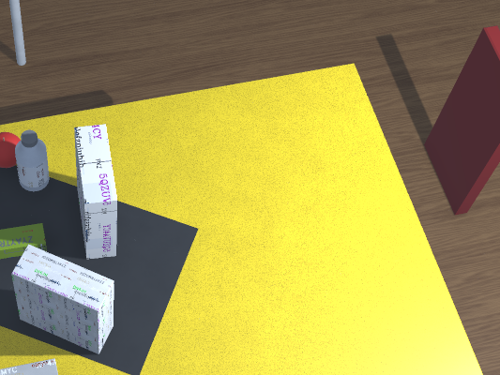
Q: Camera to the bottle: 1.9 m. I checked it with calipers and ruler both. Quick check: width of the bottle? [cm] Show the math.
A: Distance ~ 190.0 cm, as given
Opposite edges: (17, 162), (47, 159)
Size in pixels = sqrt((47 - 17)**2 + (162 - 159)**2) = 30 px
Focal length ~ 1010 px
Real size = distance * size in pixels / focal length = 190.0 * 30 / 1010 = 5.6 cm
